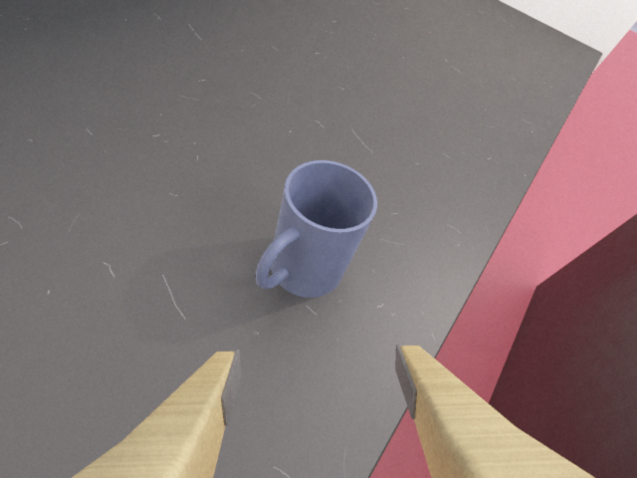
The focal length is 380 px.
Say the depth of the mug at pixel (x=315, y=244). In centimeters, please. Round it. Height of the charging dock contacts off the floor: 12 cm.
~30 cm
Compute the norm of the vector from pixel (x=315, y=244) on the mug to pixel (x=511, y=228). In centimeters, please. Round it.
~152 cm
